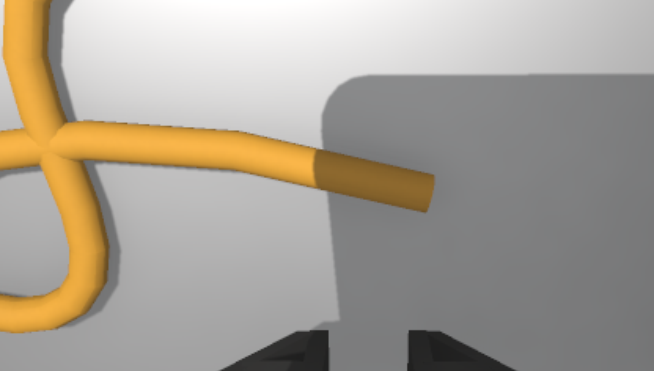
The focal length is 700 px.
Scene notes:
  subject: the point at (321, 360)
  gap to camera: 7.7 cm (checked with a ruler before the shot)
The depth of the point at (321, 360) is 7.7 cm.
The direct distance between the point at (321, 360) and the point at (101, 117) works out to 4.1 cm.
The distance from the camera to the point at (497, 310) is 9.4 cm.
